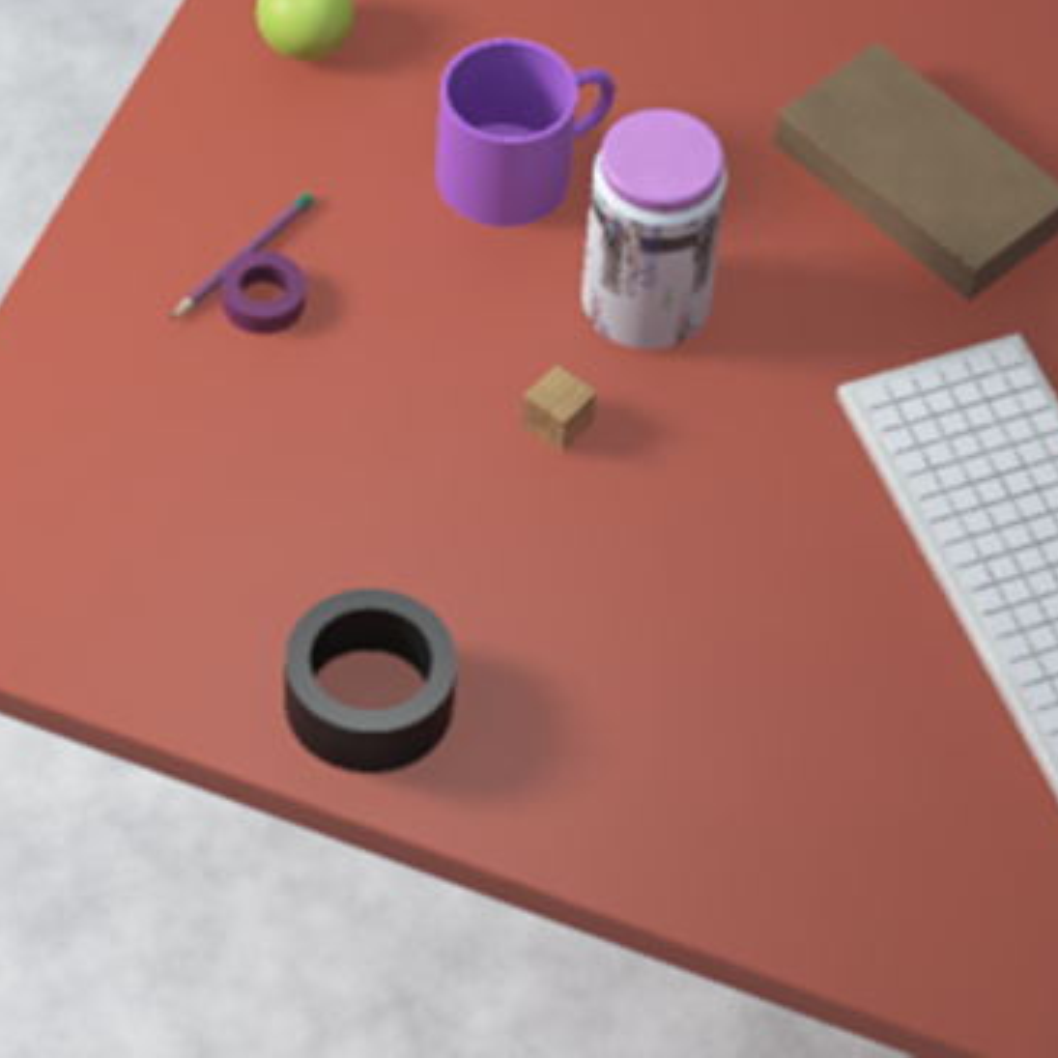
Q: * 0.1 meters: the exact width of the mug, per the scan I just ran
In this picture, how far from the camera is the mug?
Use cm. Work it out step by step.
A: Real size = 10.0 cm, as given
Endpoints: (441, 106), (569, 158)
Size in pixels = √((569 − 441)² + (158 − 106)²) = 138 px
Focal length ≈ 4680 px
Distance = focal length × real size / size in pixels = 4680 × 10.0 / 138 = 339.1 cm
